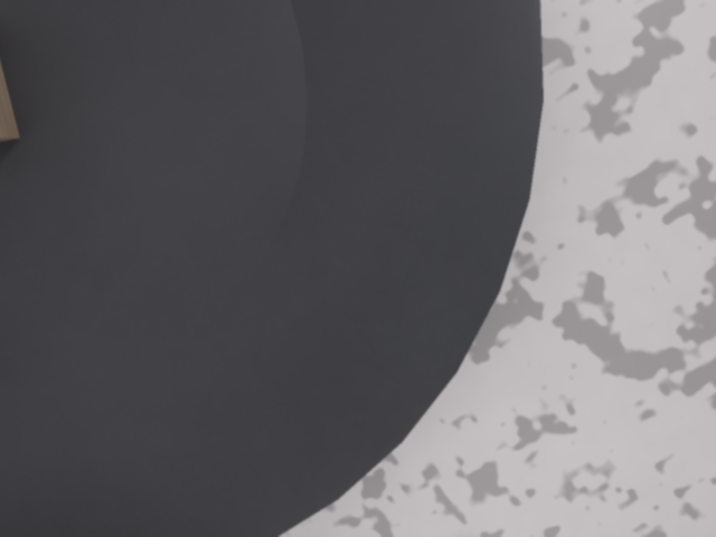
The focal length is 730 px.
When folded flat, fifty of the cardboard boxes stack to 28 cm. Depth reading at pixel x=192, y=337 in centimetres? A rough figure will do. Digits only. 20
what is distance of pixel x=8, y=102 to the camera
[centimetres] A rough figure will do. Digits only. 18
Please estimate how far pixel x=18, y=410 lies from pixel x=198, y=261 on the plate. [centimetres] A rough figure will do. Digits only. 7
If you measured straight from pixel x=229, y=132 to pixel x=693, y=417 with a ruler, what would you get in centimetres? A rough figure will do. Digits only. 15
